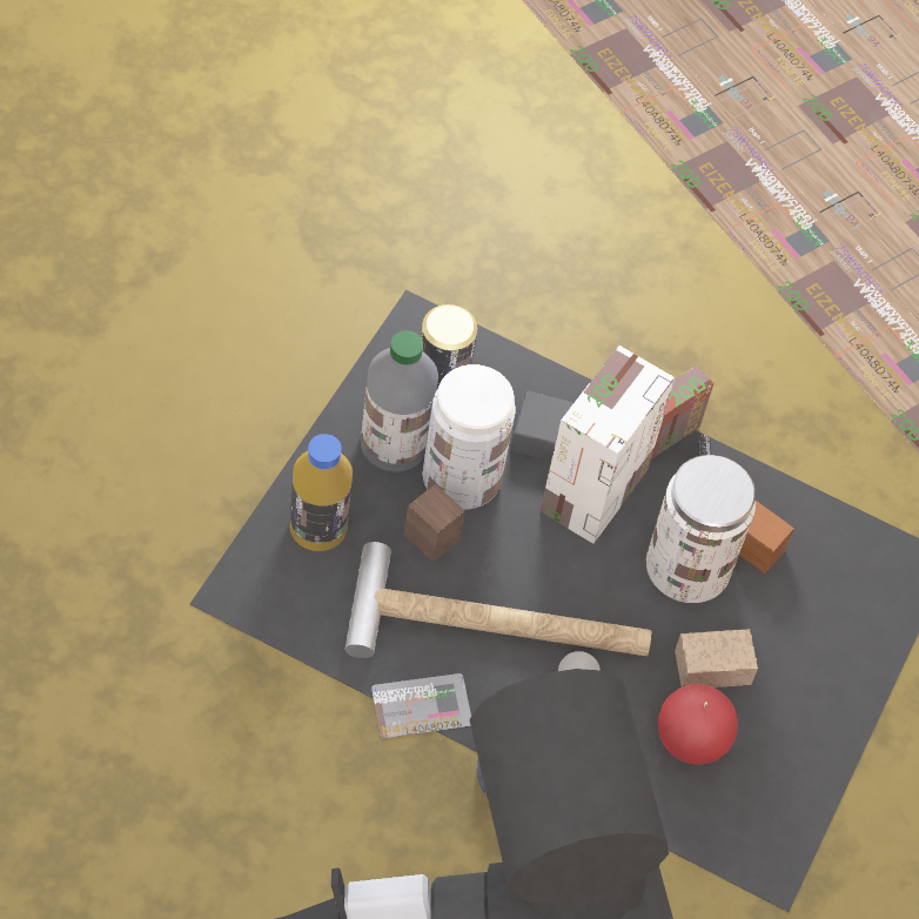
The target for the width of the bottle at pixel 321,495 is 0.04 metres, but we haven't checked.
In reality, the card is 0.05 metres wide.
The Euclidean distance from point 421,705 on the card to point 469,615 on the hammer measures 0.1 metres.
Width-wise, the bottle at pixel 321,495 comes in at 0.05 metres.
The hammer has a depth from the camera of 2.24 metres.
